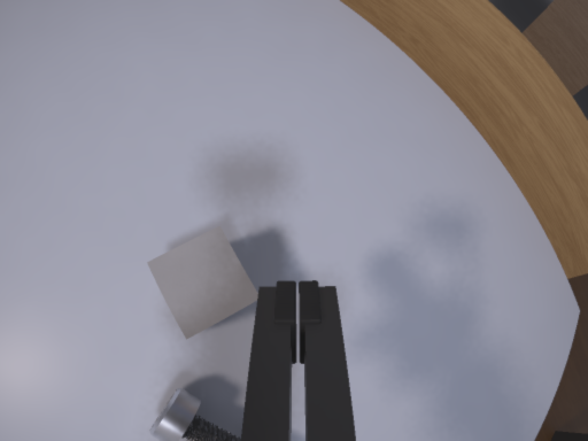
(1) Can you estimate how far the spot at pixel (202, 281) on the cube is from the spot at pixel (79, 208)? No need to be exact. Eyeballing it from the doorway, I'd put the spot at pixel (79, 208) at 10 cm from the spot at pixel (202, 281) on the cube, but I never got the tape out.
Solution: 13 cm.
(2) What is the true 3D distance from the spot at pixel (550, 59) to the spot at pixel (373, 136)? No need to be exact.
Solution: 268 cm.
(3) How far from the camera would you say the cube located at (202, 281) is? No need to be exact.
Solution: 14 cm.
